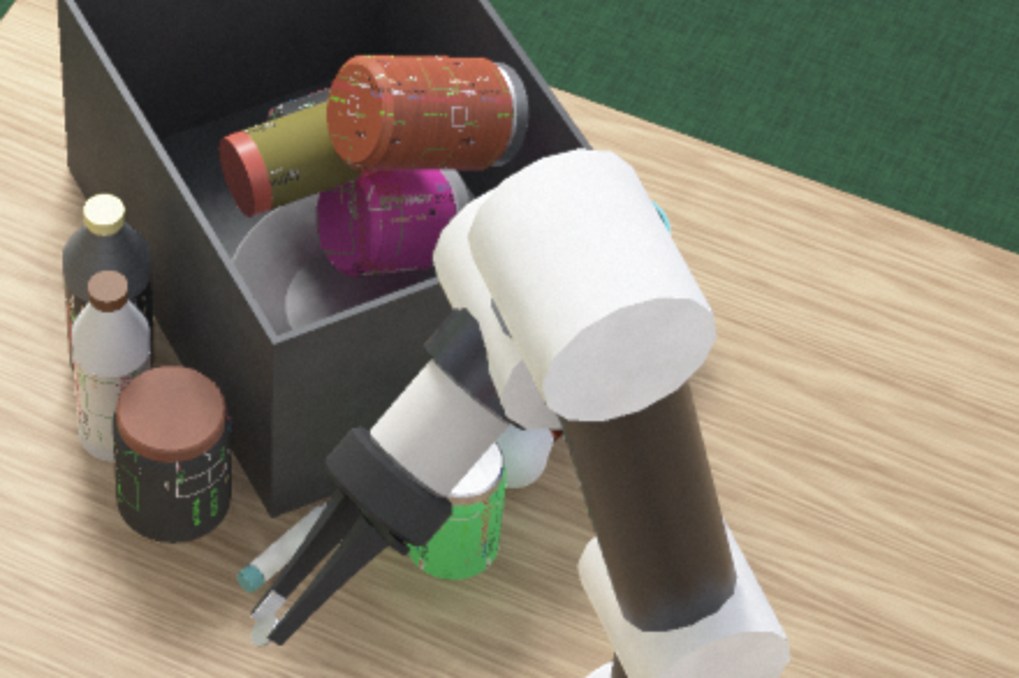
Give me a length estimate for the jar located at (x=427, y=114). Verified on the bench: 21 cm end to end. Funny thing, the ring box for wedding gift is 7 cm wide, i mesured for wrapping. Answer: 21 cm
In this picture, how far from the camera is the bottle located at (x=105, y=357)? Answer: 335 cm
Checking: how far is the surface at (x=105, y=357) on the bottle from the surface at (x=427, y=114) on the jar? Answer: 41 cm
